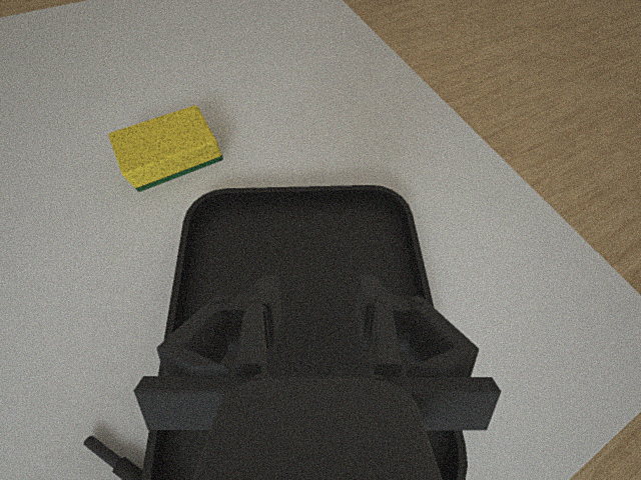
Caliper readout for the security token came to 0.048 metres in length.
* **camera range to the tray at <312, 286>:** 0.254 metres
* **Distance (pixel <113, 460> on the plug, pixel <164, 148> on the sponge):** 0.258 metres
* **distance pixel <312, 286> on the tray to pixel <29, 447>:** 0.233 metres
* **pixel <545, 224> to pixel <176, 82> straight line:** 0.47 metres
